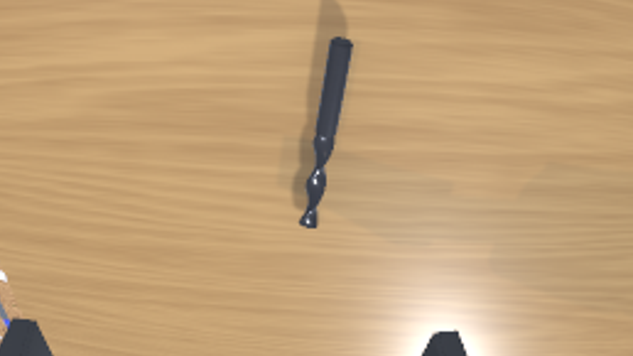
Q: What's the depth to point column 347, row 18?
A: 18 cm
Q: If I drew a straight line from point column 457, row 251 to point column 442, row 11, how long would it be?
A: 12 cm
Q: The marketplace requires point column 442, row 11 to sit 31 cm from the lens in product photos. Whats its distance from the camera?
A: 18 cm
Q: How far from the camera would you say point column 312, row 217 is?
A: 23 cm
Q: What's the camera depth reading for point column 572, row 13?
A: 18 cm
